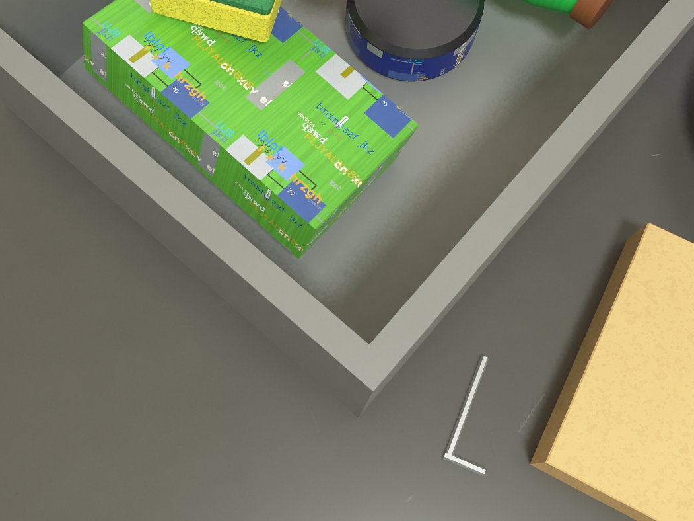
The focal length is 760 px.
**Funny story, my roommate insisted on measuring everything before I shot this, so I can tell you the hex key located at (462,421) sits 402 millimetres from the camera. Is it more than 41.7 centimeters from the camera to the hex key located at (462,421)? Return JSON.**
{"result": false}

